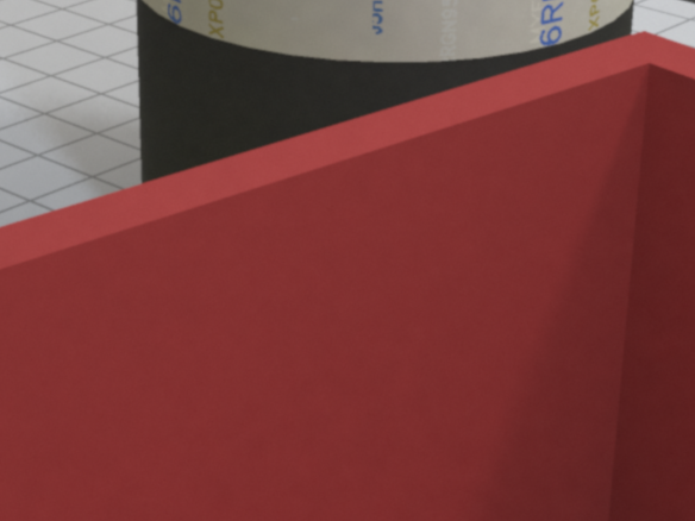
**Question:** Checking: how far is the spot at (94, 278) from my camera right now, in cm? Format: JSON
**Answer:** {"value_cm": 18.8}

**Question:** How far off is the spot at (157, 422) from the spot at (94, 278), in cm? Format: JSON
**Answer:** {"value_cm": 1.8}

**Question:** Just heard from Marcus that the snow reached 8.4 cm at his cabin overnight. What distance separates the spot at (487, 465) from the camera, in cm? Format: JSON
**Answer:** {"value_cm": 23.5}

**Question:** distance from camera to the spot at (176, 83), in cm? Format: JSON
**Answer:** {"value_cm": 31.1}

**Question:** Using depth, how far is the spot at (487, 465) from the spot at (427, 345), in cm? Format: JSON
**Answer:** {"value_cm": 2.1}

